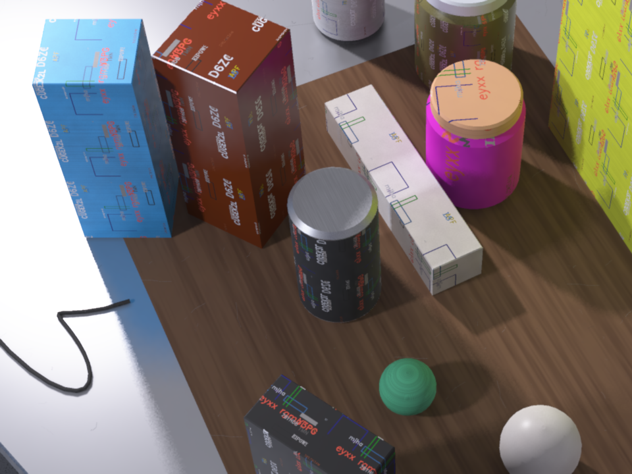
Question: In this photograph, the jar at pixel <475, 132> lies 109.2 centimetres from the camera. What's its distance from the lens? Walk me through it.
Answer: Distance = 109.2 cm, as given
There's nothing to calculate: the depth is 109.2 cm.
